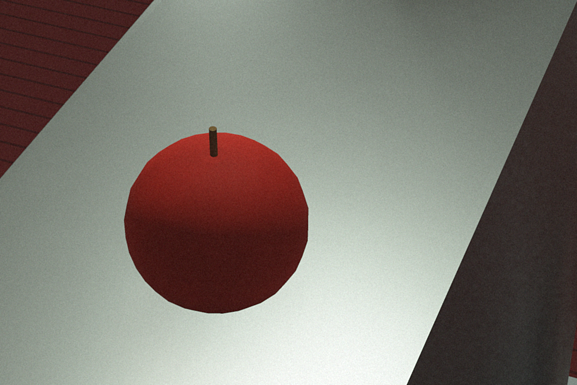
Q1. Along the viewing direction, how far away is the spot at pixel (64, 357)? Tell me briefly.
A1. Roughly 49.1 centimeters.

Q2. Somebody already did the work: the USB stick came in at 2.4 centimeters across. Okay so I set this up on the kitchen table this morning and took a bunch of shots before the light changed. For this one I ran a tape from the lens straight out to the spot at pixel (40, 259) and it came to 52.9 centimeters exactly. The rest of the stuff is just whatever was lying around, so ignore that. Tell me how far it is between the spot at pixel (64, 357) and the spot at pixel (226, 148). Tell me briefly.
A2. Straight line: 8.5 centimeters.

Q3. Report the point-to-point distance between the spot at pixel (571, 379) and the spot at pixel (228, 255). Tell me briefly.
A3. It comes to 70.6 centimeters.

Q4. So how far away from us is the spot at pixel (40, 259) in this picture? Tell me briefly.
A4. According to the information above, 52.9 centimeters.

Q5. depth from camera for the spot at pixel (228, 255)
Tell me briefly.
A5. The depth is 47.2 centimeters.

